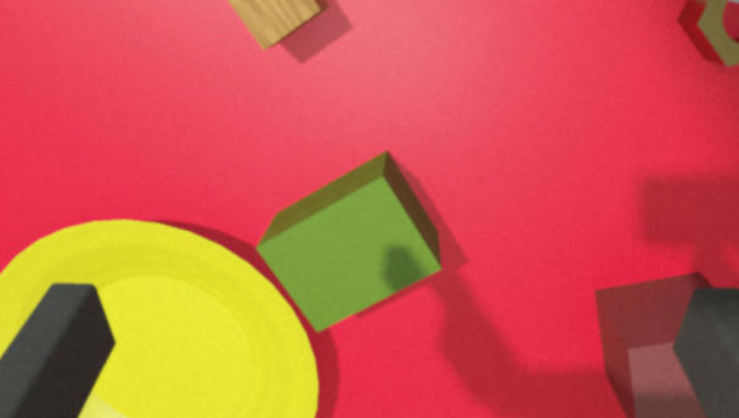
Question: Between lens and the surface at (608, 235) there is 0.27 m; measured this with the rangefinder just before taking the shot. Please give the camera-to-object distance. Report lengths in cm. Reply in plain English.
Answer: 27 centimeters.

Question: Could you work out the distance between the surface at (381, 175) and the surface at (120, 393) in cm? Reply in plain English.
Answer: 19.2 centimeters

